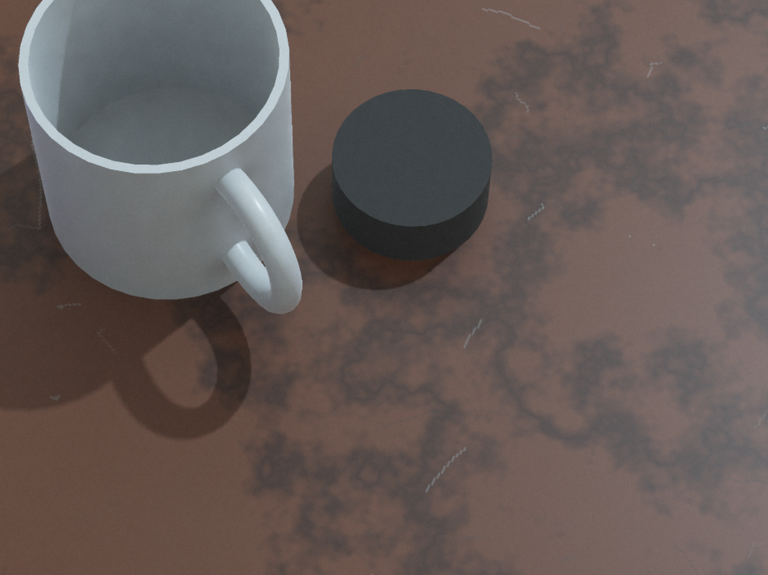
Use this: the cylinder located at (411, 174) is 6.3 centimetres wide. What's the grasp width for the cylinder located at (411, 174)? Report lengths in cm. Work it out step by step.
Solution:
Physical span = 6.3 cm (given)
No estimate is needed, so the answer is 6.3 cm.
